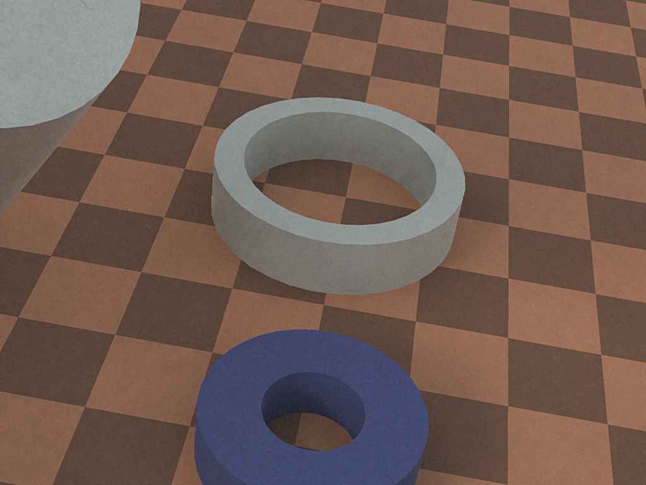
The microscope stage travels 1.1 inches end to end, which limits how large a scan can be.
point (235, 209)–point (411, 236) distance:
2.6 inches
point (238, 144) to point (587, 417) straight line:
6.6 inches
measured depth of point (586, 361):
15.4 inches
